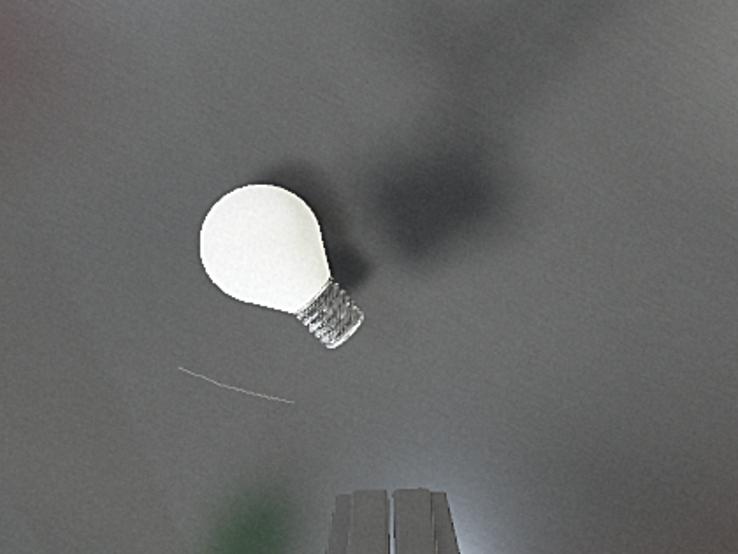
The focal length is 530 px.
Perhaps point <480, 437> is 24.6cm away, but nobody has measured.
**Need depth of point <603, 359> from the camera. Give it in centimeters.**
18.8

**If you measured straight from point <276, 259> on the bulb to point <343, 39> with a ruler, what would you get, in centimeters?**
6.7

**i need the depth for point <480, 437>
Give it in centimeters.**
20.8

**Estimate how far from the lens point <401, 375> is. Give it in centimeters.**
20

